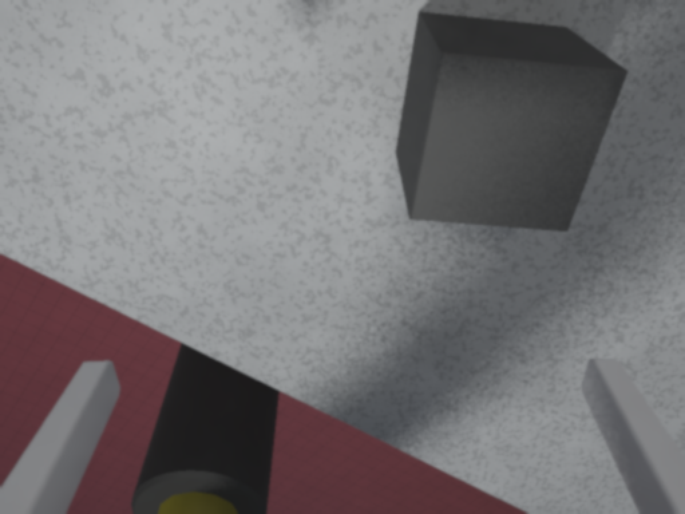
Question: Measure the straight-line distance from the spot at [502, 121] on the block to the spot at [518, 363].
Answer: 7.4 inches or so.

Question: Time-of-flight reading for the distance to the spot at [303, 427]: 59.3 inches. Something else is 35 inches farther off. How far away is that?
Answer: Going by the figure you gave, it's 94.3 inches.

